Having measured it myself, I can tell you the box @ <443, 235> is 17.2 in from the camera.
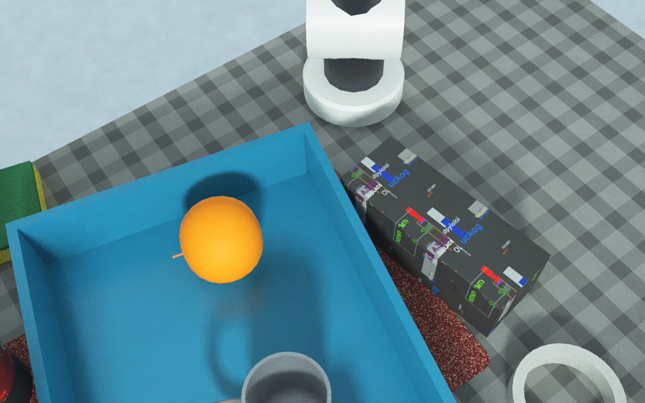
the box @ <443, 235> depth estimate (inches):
17.2
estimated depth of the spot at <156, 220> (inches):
19.5
